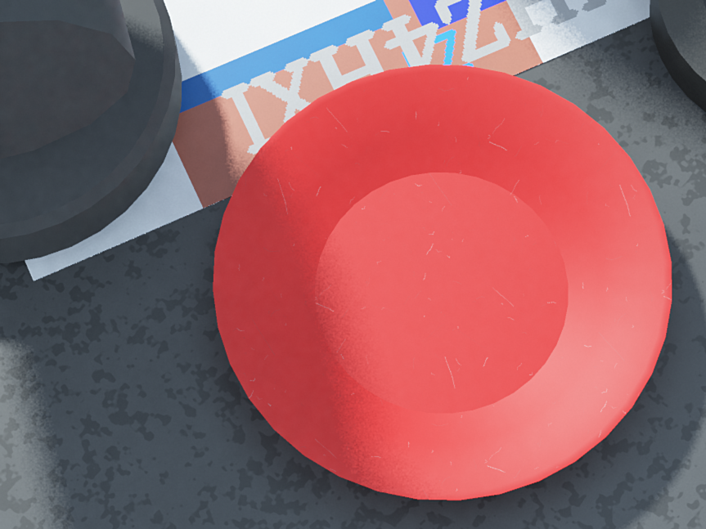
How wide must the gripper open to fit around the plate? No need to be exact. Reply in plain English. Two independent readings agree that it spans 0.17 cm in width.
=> That 0.17 cm doesn't fit this picture. I'd estimate 0.17 meters.
